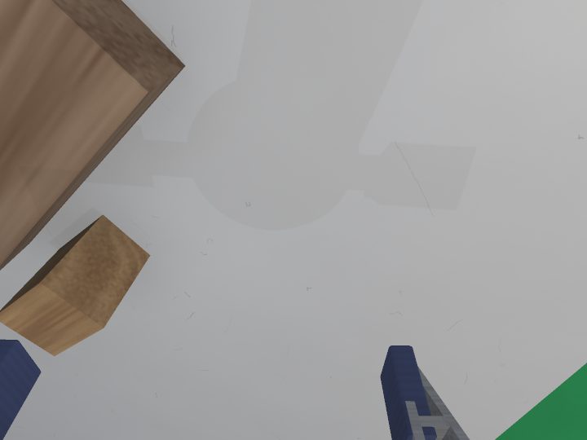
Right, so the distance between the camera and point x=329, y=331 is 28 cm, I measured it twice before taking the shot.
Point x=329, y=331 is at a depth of 28 cm.
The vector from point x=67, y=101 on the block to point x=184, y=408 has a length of 31.6 cm.
